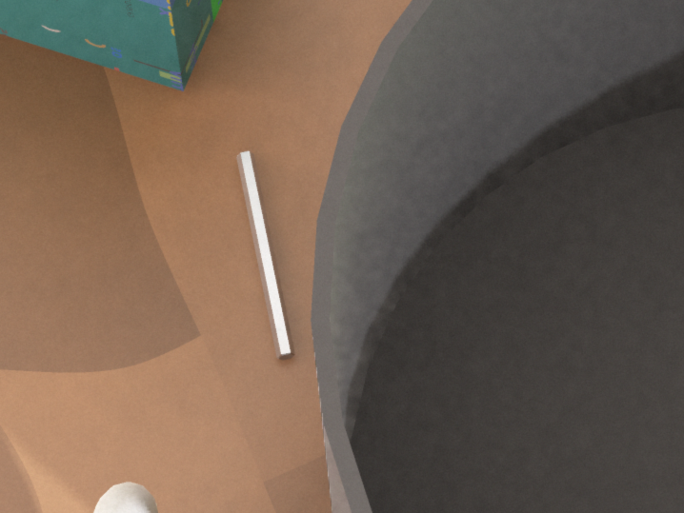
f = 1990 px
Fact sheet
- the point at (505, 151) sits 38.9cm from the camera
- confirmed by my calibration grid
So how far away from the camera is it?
38.9cm

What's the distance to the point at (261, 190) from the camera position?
around 40.4cm

